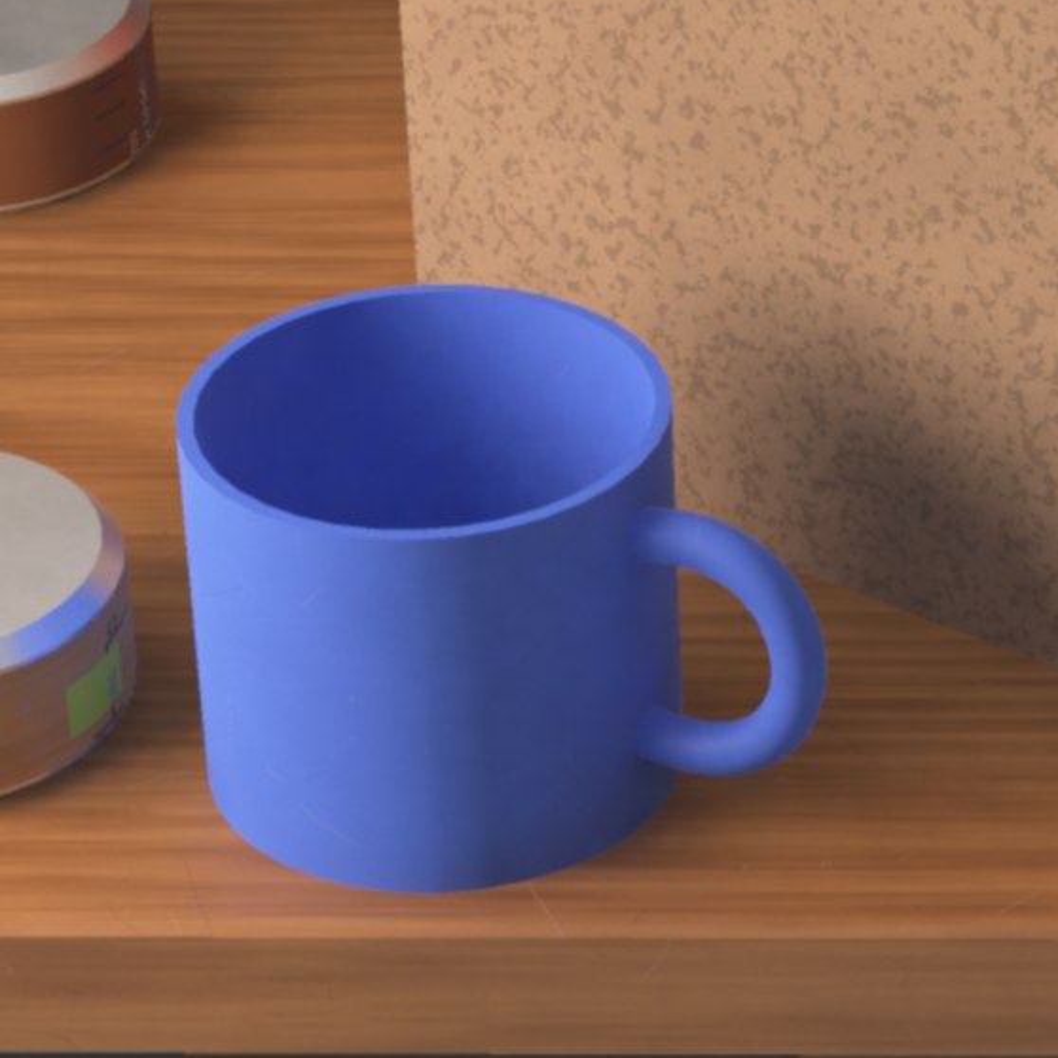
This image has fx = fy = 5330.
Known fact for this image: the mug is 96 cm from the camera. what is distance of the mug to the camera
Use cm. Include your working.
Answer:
Distance = 96.0 cm (from the question)
So the depth is 96.0 cm.
